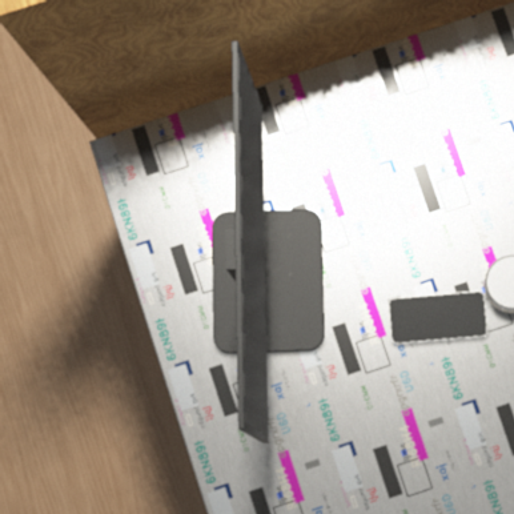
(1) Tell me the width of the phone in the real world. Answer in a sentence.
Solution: I'd estimate 7 cm.
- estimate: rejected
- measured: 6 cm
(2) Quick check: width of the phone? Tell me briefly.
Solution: 6 cm
